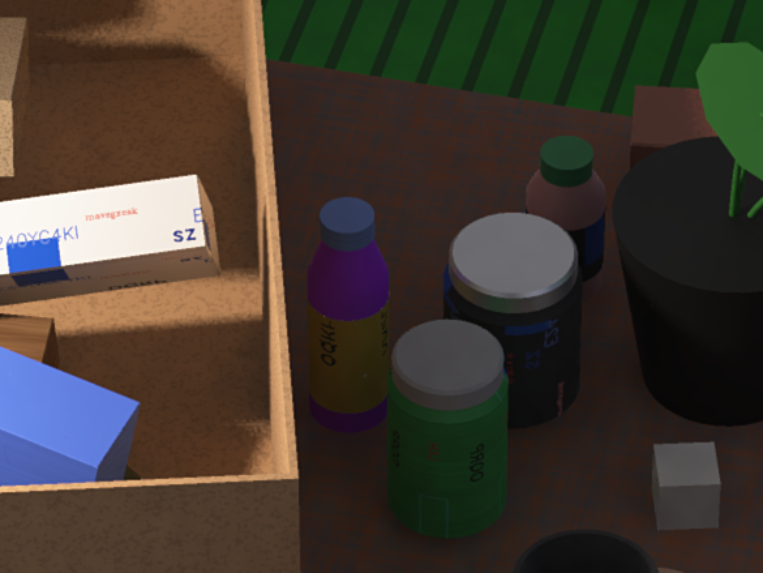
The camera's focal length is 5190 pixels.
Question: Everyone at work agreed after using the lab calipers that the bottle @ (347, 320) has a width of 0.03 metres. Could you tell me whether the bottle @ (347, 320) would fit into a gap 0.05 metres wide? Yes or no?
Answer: Yes.

